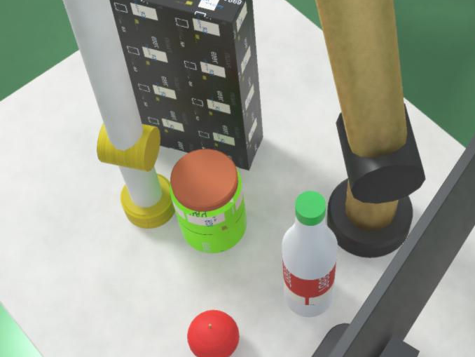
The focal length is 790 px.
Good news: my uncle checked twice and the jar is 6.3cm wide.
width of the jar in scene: 6.3cm
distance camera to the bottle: 64.4cm
